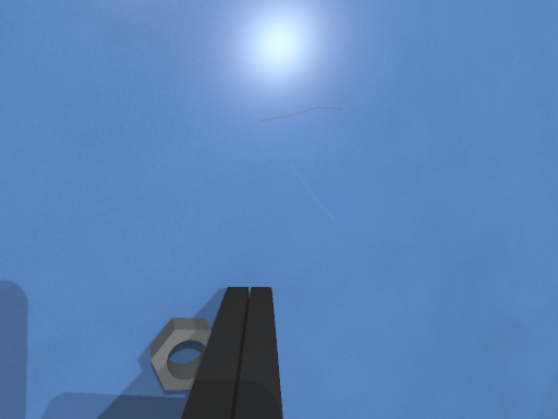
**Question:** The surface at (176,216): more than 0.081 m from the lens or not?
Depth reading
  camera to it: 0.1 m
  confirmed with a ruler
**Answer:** yes

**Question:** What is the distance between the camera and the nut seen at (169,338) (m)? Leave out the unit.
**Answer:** 0.094

